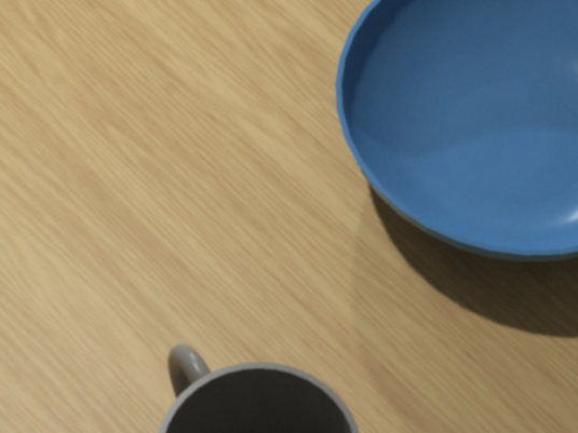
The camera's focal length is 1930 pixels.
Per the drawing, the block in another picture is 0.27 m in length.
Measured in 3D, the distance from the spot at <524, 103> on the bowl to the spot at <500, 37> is 0.04 m.
